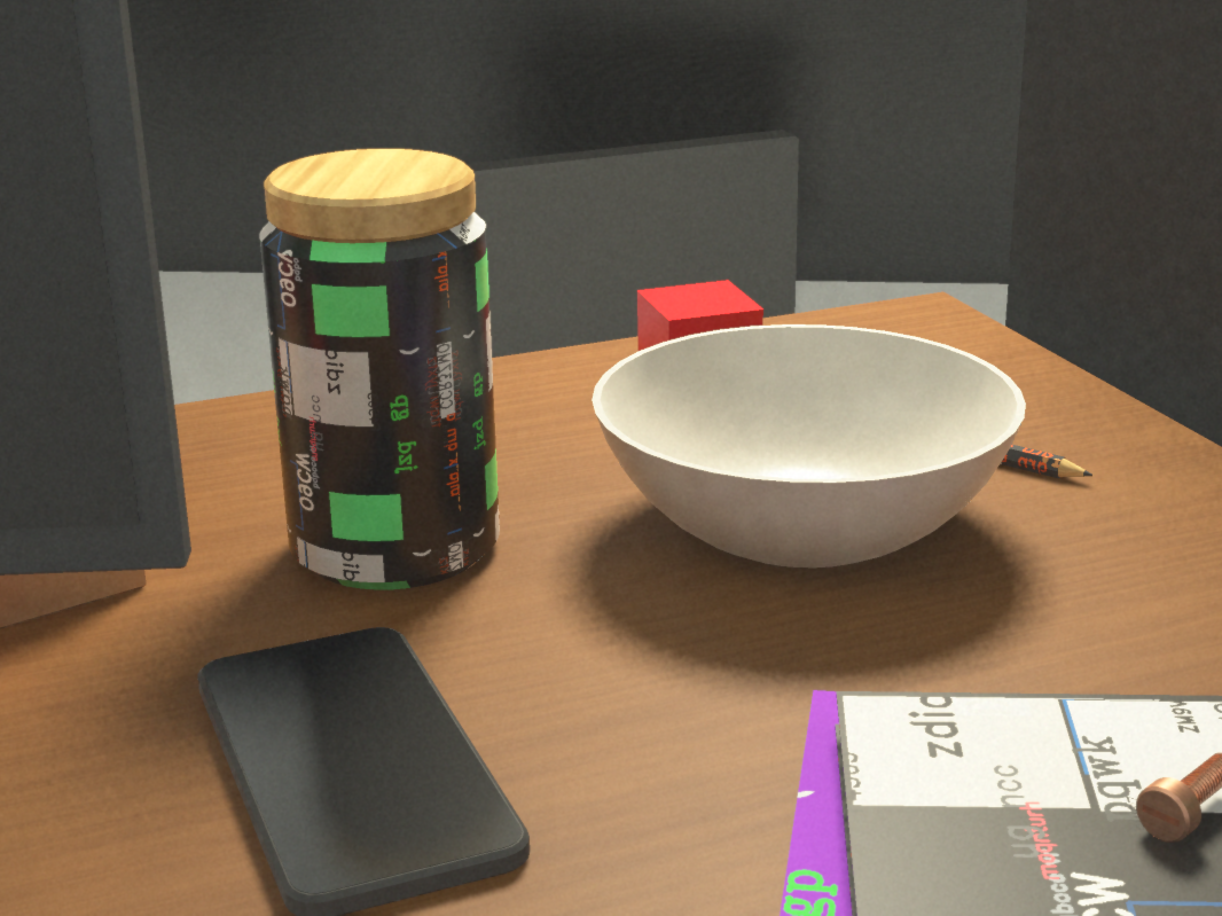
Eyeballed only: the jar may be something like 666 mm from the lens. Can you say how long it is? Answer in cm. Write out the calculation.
Depth ≈ 66.9 cm
Edges: (369, 149), (389, 589)
Size in the image = √((389 − 369)² + (589 − 149)²) = 440 px
Focal length ≈ 1900 px
Real size = depth × size in the image ÷ focal length = 66.9 × 440 ÷ 1900 = 15.5 cm
